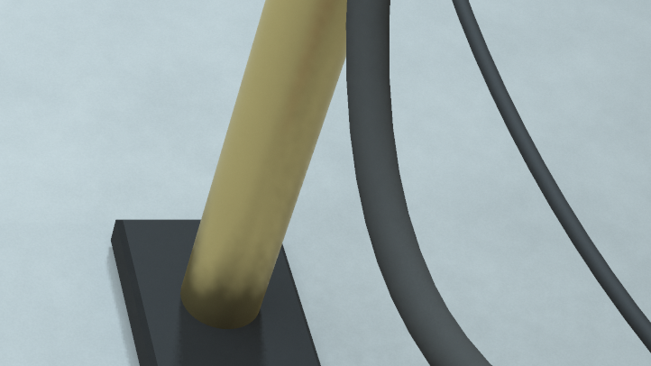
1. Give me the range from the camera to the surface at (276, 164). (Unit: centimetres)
About 58.3 centimeters.
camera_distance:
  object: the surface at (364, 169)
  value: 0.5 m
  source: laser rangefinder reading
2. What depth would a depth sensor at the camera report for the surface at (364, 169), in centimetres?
That's 50 centimeters.
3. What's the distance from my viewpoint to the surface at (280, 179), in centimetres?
It's 58.5 centimeters away.
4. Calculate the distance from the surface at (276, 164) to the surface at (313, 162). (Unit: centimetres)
It comes to 15.2 centimeters.
